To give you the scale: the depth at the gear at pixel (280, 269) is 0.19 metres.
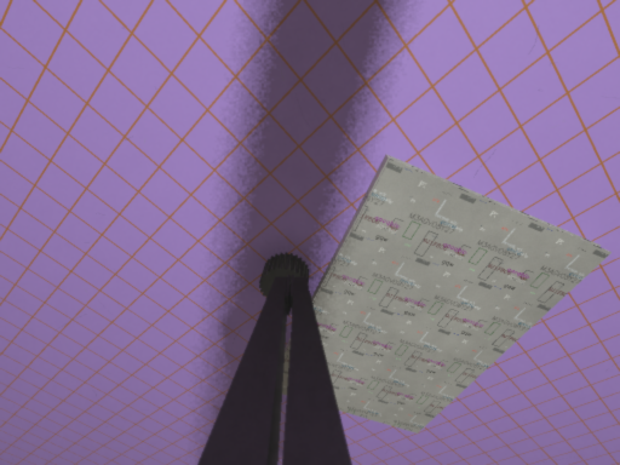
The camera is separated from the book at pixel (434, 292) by 0.2 metres.
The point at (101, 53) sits 0.15 metres from the camera.
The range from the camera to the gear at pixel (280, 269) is 0.19 metres.
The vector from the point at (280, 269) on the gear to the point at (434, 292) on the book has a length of 0.11 metres.
